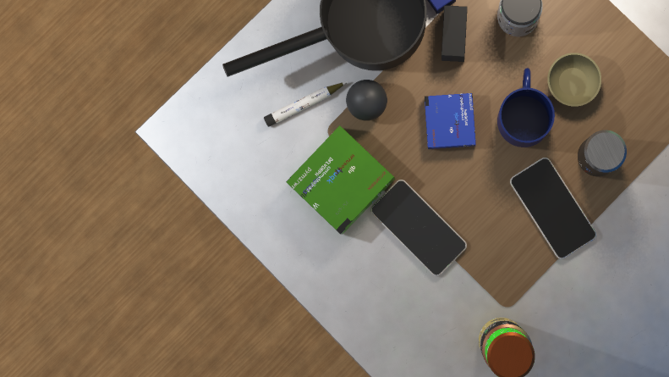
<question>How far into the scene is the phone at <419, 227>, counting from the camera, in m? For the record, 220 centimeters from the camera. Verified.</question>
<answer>2.2 meters</answer>
